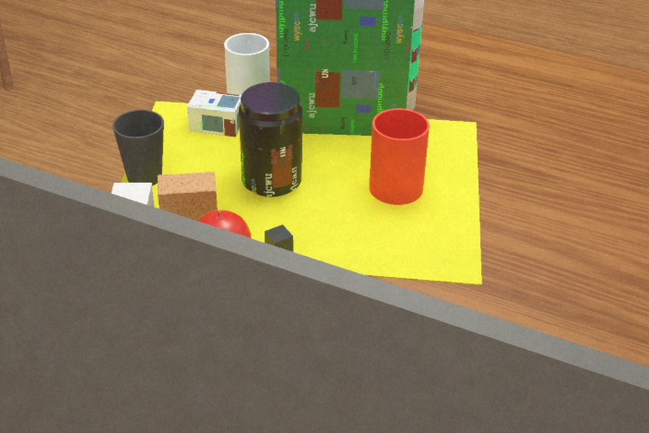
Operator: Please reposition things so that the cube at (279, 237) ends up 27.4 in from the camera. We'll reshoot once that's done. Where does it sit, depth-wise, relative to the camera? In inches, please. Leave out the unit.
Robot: 51.1
